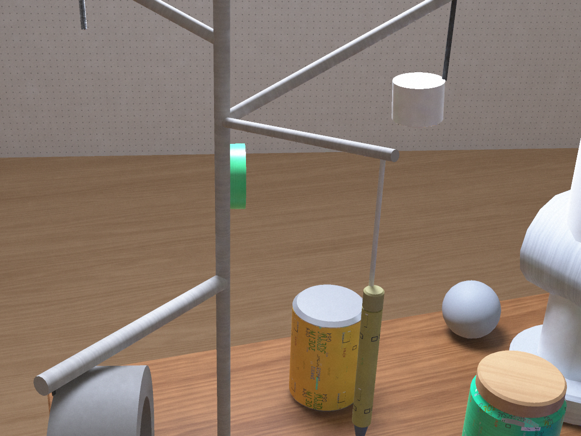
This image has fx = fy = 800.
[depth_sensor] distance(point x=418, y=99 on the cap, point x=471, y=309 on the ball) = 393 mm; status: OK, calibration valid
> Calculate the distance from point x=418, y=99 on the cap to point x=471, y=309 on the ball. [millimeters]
393
